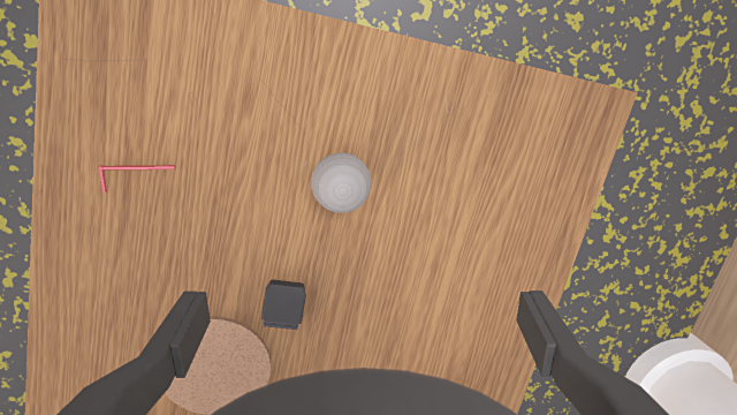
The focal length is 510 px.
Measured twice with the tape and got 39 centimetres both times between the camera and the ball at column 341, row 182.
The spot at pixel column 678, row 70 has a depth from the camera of 44.3 centimetres.
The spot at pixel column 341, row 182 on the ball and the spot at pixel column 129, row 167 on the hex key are 17.4 centimetres apart.
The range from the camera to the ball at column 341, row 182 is 39 centimetres.
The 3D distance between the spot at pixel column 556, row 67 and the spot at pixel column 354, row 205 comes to 20.7 centimetres.
